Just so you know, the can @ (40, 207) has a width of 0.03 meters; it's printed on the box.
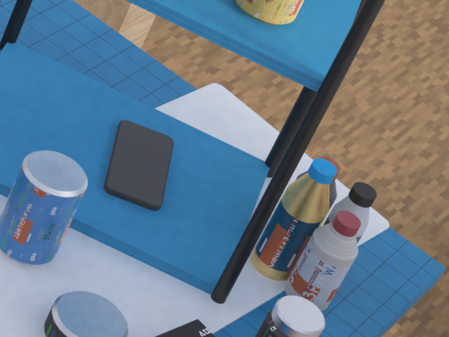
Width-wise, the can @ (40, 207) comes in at 0.03 meters.
